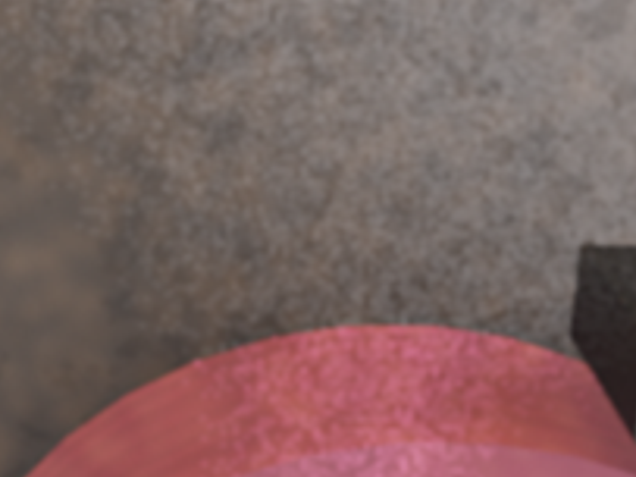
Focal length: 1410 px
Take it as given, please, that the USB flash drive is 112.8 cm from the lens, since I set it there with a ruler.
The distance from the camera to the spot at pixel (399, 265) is 17.2 cm.
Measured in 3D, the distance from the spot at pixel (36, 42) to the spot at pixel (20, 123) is 1 cm.
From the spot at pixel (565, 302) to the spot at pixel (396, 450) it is 3.5 cm.
